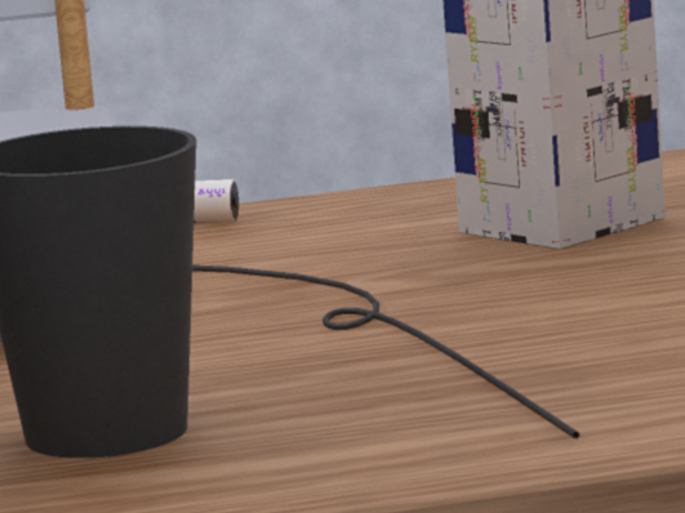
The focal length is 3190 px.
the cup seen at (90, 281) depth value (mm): 1189
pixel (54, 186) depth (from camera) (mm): 1176
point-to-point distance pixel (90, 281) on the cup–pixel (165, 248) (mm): 32
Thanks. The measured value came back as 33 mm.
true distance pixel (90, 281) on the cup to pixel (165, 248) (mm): 33
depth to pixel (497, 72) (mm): 1532
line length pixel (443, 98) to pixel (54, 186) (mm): 3510
